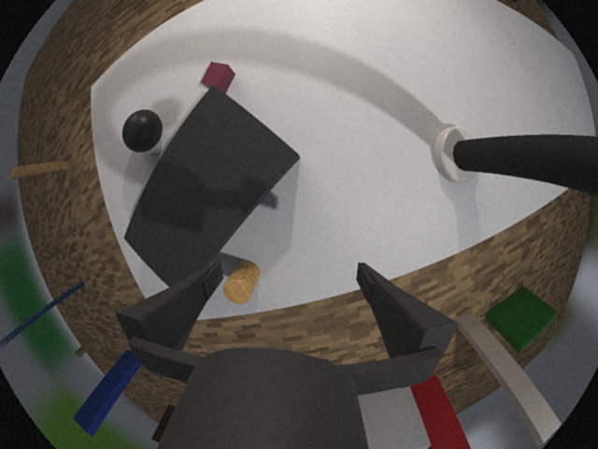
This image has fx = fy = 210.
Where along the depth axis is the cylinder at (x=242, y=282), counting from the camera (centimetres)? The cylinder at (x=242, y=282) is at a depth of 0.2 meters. 20 centimetres
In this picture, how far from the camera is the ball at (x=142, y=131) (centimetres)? 16.5 centimetres
